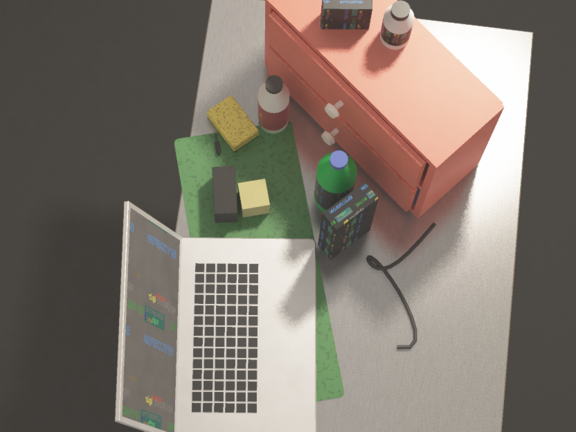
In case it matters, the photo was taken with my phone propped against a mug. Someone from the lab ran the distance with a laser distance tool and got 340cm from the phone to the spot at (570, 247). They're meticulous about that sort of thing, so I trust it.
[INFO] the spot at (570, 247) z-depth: 340cm
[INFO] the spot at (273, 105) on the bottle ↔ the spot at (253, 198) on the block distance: 17cm
